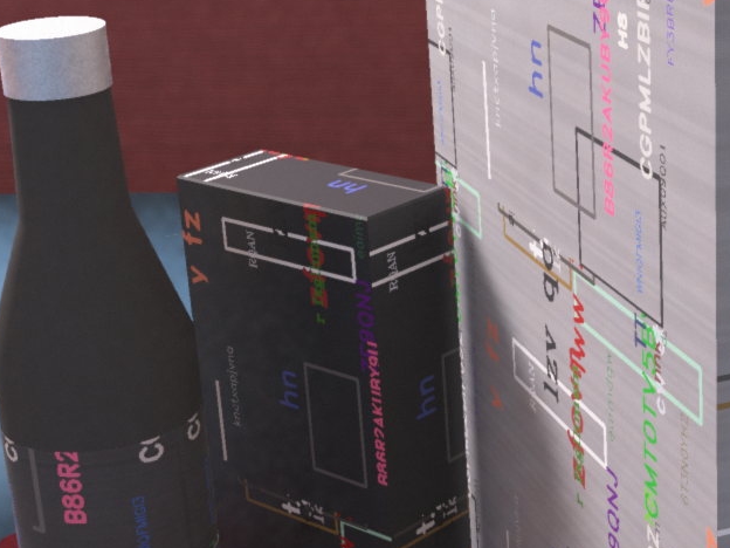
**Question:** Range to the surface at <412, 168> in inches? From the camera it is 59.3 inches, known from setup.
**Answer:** 59.3 inches

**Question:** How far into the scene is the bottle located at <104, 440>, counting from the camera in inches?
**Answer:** 26.7 inches

